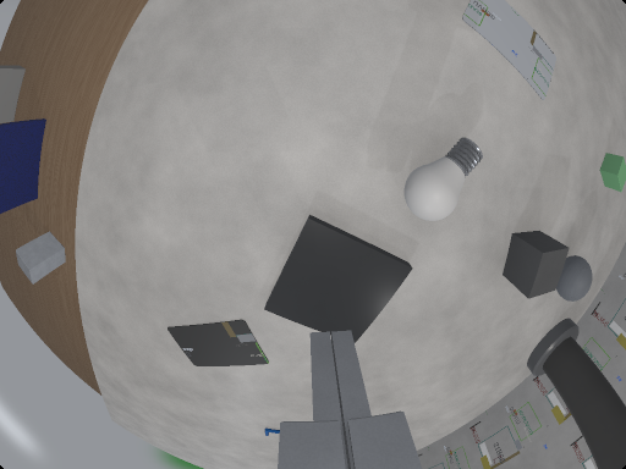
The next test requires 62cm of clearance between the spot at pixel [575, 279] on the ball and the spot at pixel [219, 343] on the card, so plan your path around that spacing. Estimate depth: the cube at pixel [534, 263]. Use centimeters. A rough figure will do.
11cm
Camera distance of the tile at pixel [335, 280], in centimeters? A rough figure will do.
15cm
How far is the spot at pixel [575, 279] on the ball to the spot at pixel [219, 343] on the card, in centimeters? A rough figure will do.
32cm
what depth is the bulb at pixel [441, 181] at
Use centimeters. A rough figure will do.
10cm
